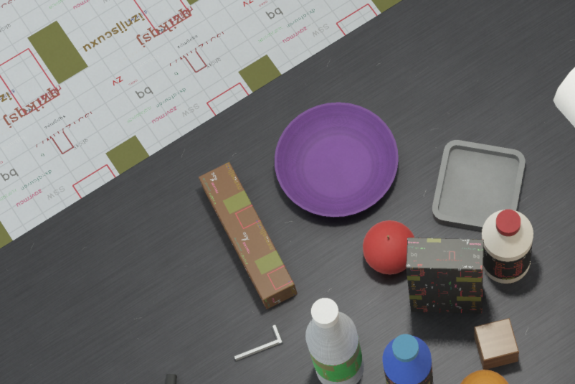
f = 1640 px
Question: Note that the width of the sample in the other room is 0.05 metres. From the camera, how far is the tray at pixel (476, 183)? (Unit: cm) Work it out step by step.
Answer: Actual span ≈ 10.8 cm
Endpoints: (438, 179), (519, 194)
Span in the image = √((519 - 438)² + (194 - 179)²) = 82 px
Distance = focal length · actual span / span in the image = 1640 · 10.8 / 82 = 216.0 cm
